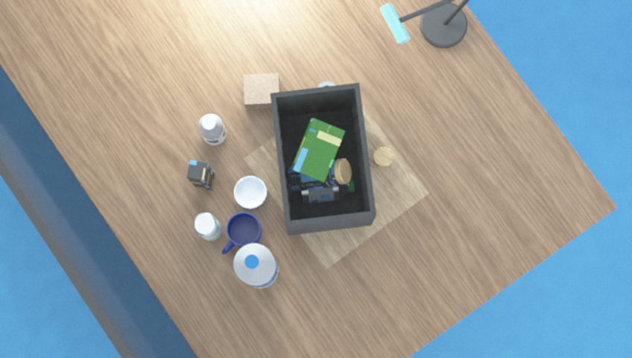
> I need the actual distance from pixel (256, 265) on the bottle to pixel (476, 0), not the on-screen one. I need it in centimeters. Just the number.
171
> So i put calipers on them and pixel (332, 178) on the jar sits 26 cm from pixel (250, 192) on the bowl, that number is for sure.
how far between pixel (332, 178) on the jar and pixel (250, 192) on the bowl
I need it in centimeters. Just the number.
26
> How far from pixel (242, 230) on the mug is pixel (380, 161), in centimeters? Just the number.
38
